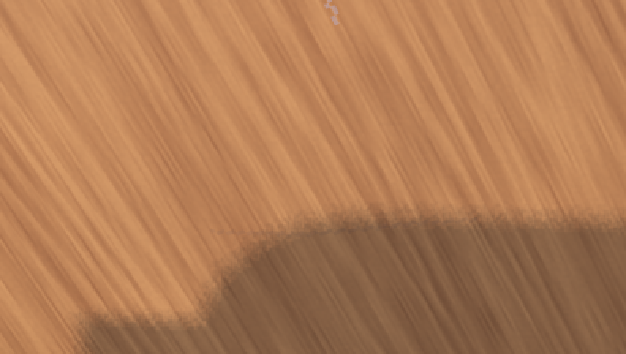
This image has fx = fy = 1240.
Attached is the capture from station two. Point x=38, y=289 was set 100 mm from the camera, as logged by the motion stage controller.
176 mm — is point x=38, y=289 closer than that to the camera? Yes
